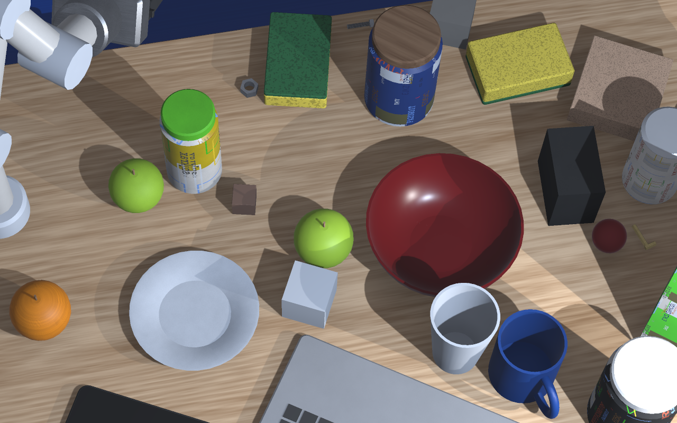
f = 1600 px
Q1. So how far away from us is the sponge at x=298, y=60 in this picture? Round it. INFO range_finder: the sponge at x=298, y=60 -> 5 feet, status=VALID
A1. 5 feet

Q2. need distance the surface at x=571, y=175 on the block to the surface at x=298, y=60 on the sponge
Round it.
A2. approx. 1 foot

